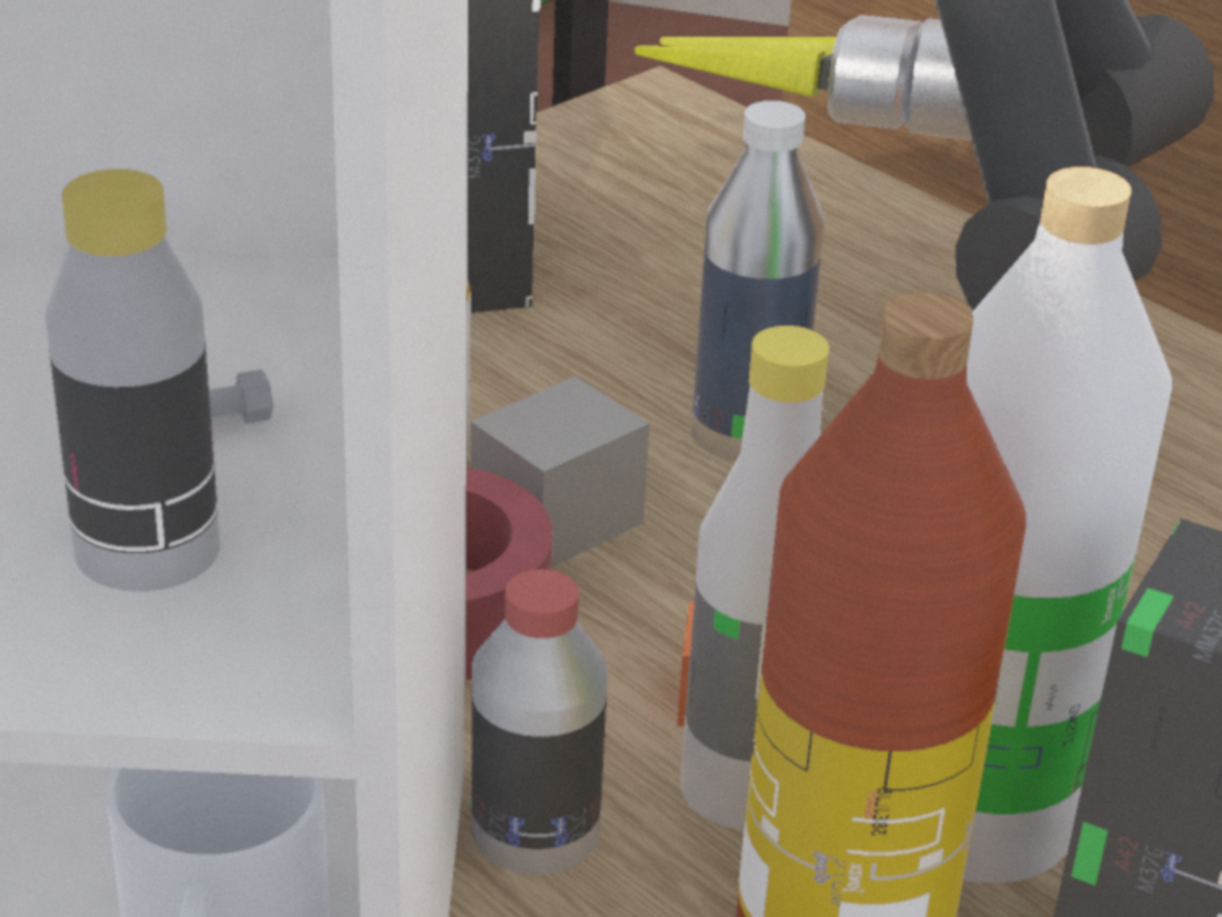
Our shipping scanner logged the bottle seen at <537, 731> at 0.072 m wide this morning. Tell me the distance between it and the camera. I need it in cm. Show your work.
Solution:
Physical span ~ 7.2 cm (from the question)
Endpoints: (473, 720), (604, 723)
Span in pixels = sqrt((604 - 473)**2 + (723 - 720)**2) = 131 px
Focal length ~ 2410 px
Depth = focal length * physical span / span in pixels = 2410 * 7.2 / 131 = 132.5 cm
